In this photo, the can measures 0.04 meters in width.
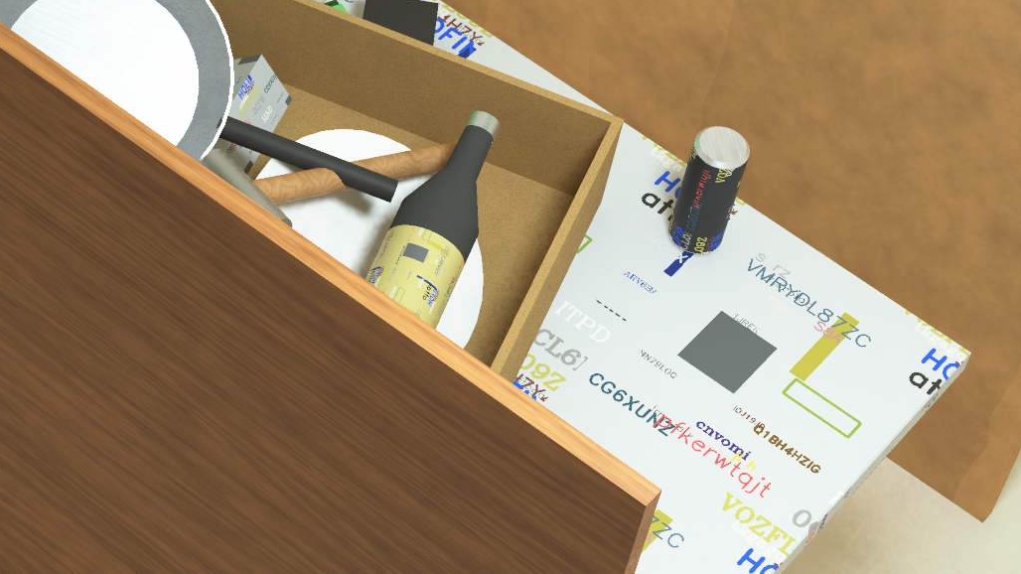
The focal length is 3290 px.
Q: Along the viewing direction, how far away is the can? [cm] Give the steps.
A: Actual size: about 4.0 cm (given)
Endpoints: (682, 181), (734, 198)
Apparent size = sqrt((734 - 682)^2 + (198 - 181)^2) = 55 px
Distance from the camera = focal length * actual size / apparent size = 3290 * 4.0 / 55 = 239.3 cm
